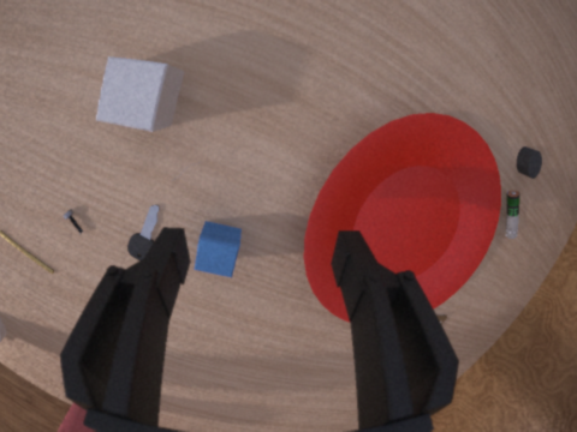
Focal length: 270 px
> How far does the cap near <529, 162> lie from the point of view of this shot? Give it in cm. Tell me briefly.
The cap near <529, 162> sits about 17.3 cm away.
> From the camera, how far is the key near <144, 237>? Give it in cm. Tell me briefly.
Maybe 17.5 cm.
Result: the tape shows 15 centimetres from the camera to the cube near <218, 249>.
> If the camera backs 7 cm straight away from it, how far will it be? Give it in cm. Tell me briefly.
That would be 22 cm.
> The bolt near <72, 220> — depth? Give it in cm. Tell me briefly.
14.9 cm.
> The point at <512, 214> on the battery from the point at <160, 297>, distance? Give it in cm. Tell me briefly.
Straight line: 27.6 cm.
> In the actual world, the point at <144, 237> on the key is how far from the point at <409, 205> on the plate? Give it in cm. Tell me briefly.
It comes to 18.6 cm.
